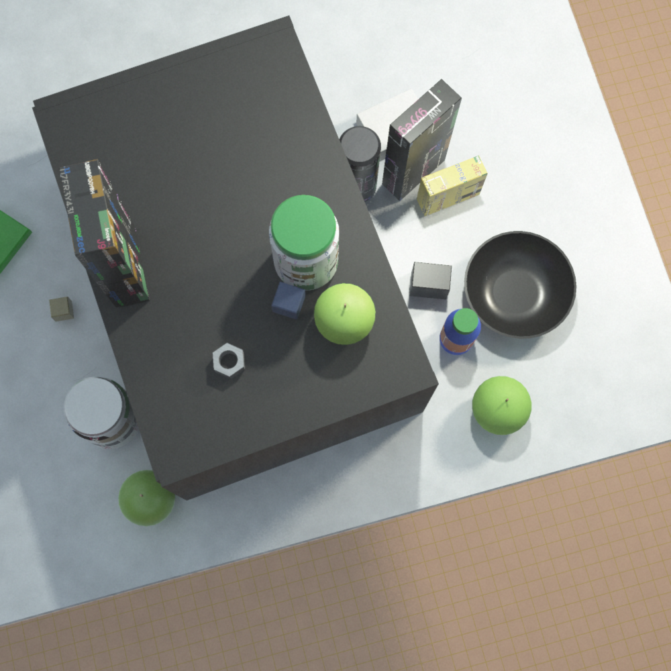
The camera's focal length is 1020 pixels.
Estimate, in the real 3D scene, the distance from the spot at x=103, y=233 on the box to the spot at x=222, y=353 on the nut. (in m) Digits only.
0.213
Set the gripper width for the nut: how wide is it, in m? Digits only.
0.033
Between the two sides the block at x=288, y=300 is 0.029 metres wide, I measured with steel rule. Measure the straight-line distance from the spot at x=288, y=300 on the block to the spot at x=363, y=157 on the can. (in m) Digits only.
0.221
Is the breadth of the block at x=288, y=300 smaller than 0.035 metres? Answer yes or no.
Yes
